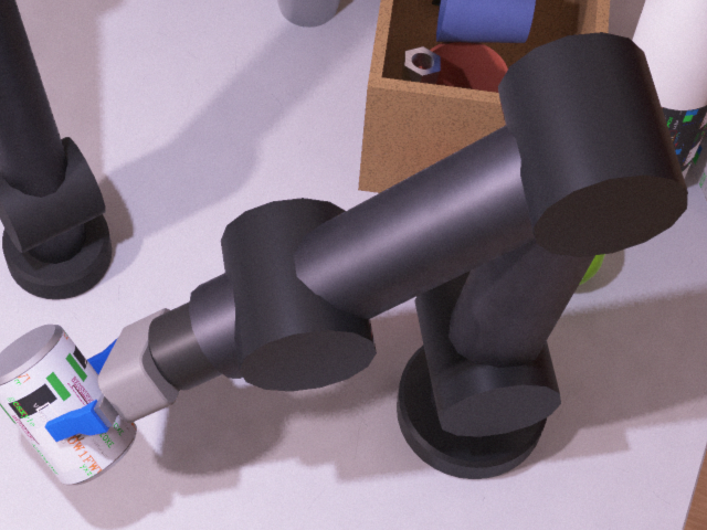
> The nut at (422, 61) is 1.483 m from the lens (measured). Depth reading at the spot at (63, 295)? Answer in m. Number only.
1.45
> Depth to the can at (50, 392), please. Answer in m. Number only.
1.221
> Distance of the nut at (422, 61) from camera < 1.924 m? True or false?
true
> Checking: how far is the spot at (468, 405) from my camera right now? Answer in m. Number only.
1.263
